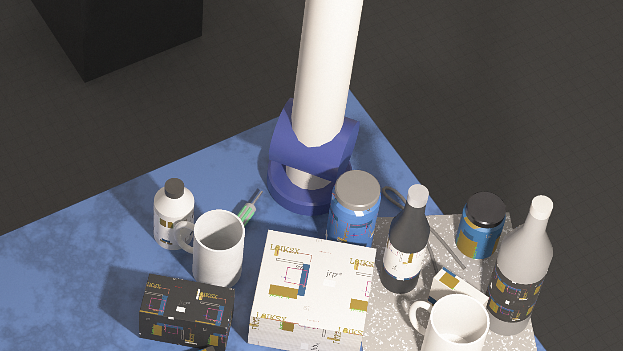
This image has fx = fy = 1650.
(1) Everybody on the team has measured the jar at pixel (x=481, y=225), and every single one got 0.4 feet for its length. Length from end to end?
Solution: 0.4 feet.
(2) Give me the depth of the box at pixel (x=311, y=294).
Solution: 8.8 feet.
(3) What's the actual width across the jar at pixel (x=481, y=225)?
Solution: 0.2 feet.
